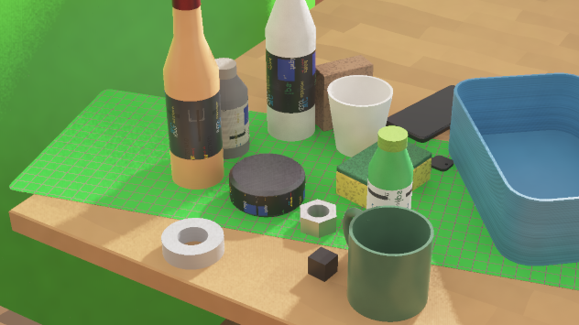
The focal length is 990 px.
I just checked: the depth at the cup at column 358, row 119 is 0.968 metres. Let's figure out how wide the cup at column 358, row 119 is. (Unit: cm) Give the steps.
Depth = 96.8 cm (as stated)
Opposite edges: (331, 119), (388, 110)
Apparent span = √((388 − 331)² + (119 − 110)²) = 58 px
Actual span = depth × apparent span ÷ focal length = 96.8 × 58 ÷ 990 = 5.7 cm
